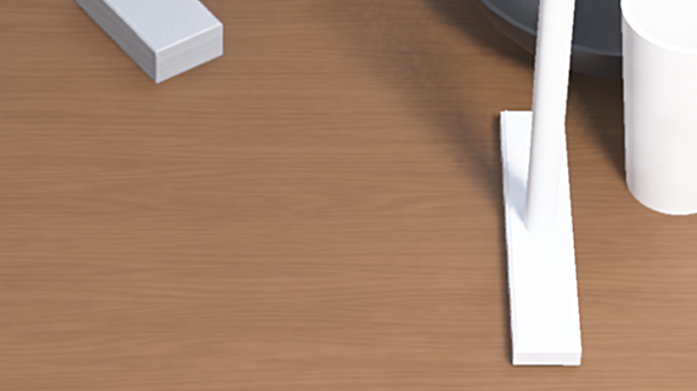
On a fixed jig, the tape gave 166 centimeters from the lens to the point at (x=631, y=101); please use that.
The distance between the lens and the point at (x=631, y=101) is 166 centimeters.
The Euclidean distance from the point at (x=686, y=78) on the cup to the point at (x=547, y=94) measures 7 centimeters.
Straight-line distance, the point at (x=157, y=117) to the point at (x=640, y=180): 23 centimeters.
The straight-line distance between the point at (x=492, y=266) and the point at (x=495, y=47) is 15 centimeters.
